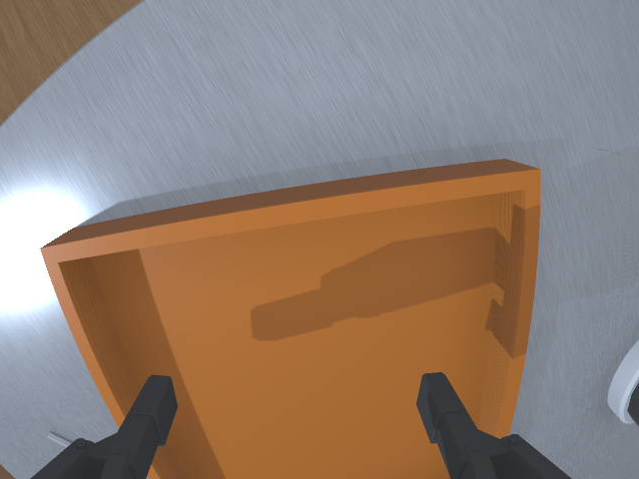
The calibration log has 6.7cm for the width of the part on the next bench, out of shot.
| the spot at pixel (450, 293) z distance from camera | 18.8cm. |
